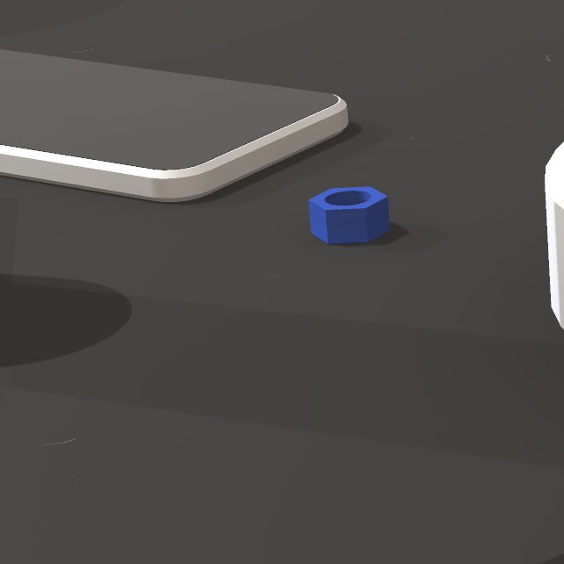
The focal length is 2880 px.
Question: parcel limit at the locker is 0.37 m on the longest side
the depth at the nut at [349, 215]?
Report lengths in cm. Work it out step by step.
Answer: Actual size ≈ 1.8 cm
Edges: (310, 217), (388, 213)
Apparent size = sqrt((388 - 310)^2 + (217 - 213)^2) = 78 px
Distance = focal length * actual size / apparent size = 2880 * 1.8 / 78 = 66.5 cm
